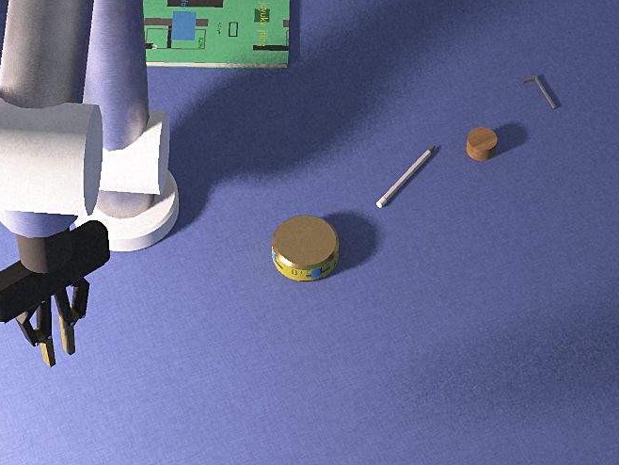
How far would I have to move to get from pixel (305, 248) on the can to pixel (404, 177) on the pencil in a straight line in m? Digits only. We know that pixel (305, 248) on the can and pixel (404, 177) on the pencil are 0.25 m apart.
0.25
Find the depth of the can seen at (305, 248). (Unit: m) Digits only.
2.9
